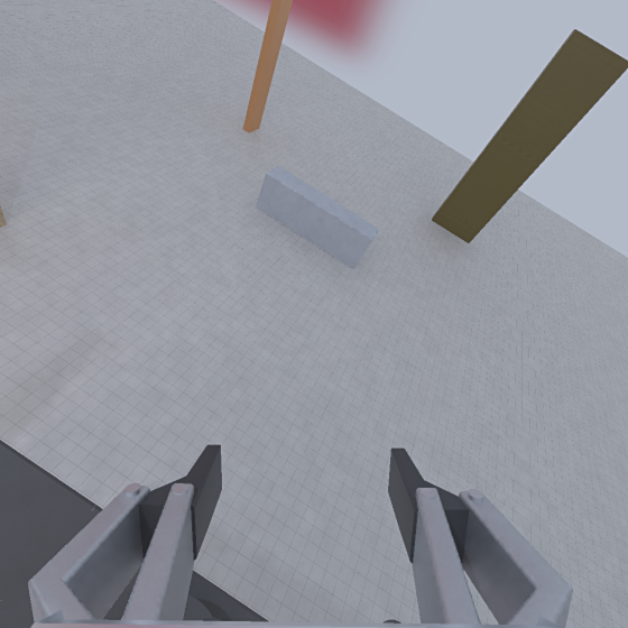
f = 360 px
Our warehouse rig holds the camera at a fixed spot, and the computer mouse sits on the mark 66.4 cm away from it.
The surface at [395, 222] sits 243.3 cm from the camera.
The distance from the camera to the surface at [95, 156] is 174.7 cm.
